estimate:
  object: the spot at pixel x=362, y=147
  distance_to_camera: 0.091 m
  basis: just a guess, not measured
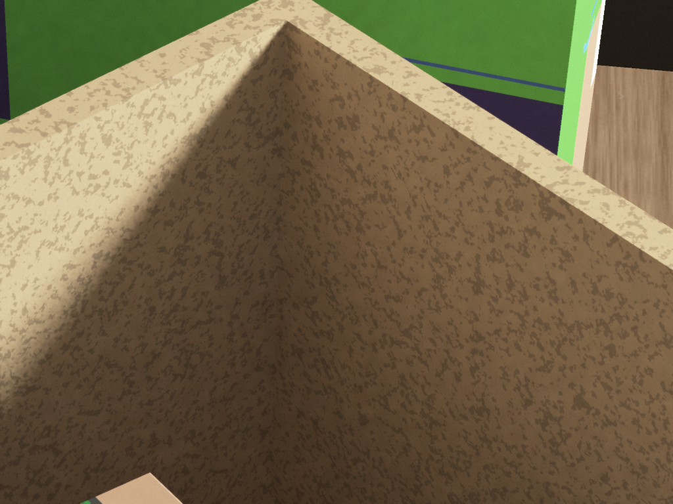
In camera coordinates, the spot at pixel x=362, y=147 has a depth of 0.519 m.
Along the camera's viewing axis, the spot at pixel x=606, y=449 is 0.501 m out.
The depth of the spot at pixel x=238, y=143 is 0.529 m.
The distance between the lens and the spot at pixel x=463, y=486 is 0.545 m.
